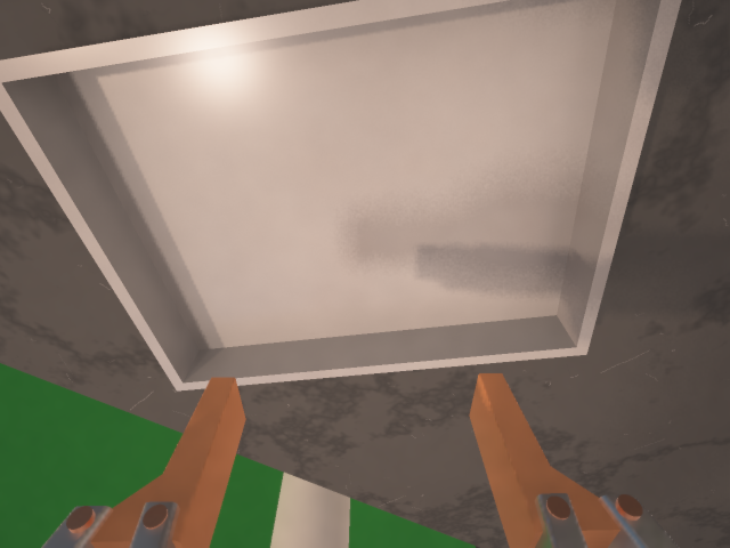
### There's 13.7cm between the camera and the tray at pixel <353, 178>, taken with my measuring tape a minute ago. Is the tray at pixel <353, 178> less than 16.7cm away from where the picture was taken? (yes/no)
yes

